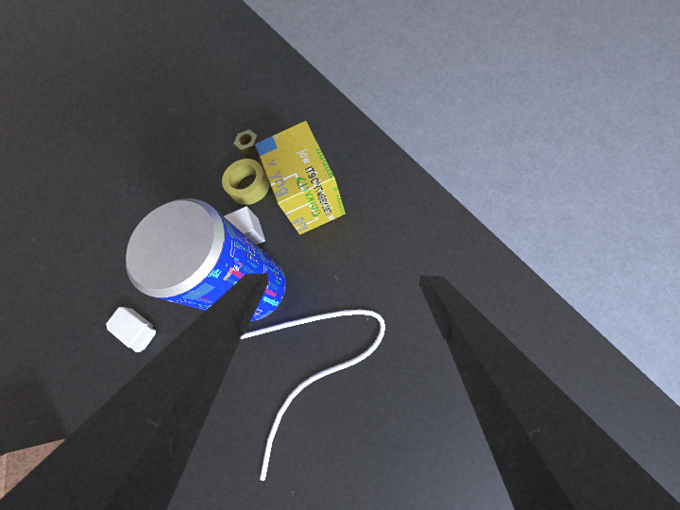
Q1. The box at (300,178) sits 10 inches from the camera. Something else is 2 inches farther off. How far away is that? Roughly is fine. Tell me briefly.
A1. It works out to 12 inches.

